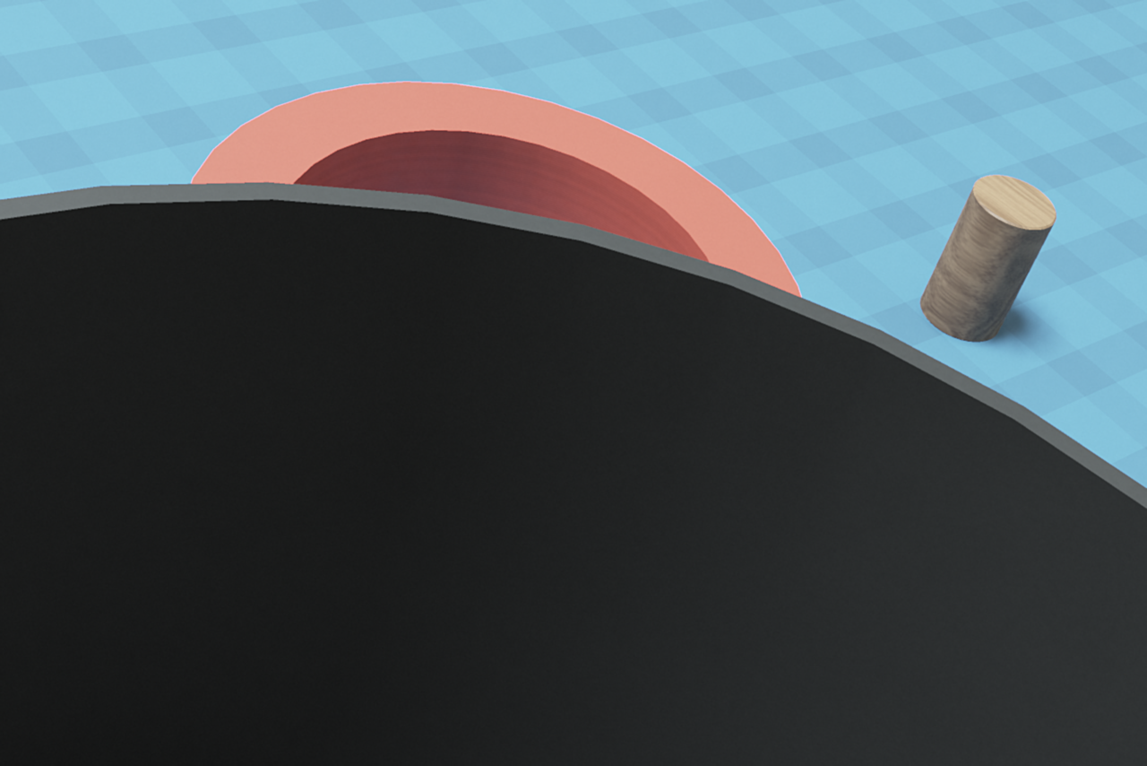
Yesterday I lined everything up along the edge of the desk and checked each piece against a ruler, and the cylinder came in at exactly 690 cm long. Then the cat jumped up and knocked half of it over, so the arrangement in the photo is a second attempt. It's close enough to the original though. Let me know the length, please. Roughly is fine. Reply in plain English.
It looks closer to 4 cm, so I'd double-check that 690 cm.
